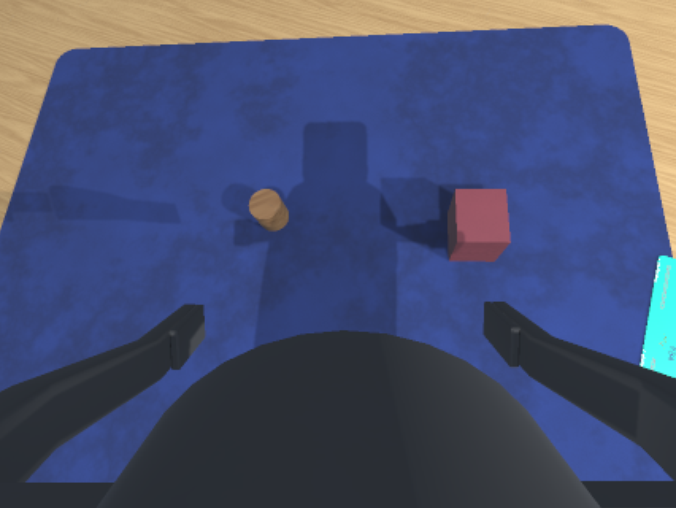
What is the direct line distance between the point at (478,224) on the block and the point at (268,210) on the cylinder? 0.141 m
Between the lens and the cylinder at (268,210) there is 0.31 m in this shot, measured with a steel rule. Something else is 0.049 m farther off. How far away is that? 0.359 m
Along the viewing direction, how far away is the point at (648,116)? 0.324 m
